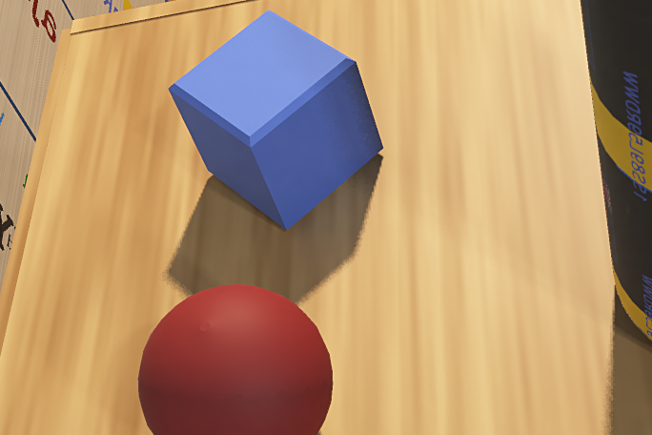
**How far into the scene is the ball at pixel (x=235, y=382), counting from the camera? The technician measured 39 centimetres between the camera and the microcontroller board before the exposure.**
23.1 centimetres

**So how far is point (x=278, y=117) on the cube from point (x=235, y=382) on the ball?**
7.2 centimetres

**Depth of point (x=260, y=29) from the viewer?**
30 centimetres

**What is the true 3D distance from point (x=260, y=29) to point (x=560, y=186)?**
8.2 centimetres

